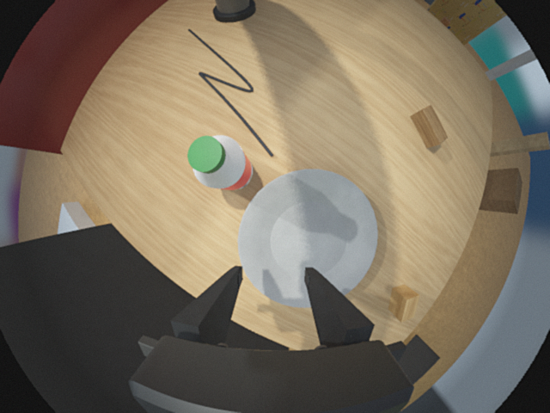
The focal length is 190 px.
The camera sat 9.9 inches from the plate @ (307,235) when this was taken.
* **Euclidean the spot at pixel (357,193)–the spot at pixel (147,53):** 18.9 inches
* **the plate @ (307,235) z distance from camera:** 9.9 inches
